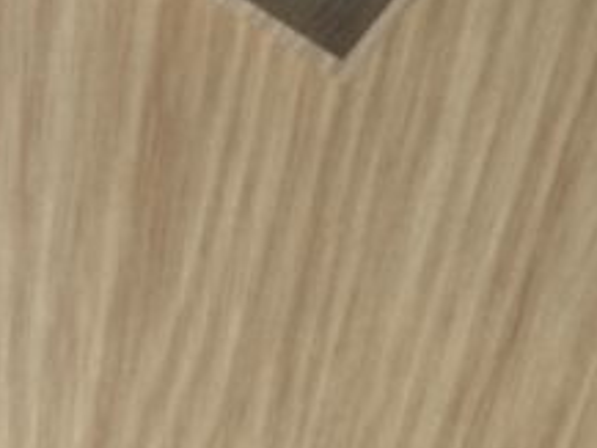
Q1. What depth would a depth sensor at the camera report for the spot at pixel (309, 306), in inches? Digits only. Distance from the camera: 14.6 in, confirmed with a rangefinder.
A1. 14.6

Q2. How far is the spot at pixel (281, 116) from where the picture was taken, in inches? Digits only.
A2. 13.4

